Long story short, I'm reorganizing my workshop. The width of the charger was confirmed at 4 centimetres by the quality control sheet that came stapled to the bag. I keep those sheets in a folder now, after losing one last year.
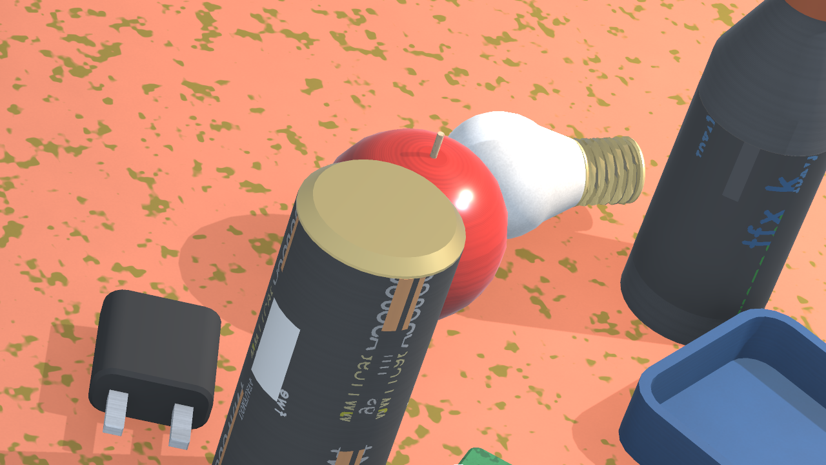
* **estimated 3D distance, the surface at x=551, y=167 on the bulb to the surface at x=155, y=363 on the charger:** 18 centimetres.
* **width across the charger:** 4 centimetres.
